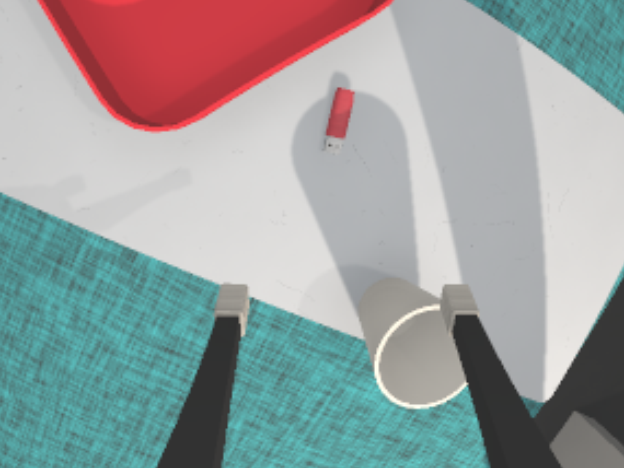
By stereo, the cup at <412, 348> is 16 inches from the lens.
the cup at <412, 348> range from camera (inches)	16
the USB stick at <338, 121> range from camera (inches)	15
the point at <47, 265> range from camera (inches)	15
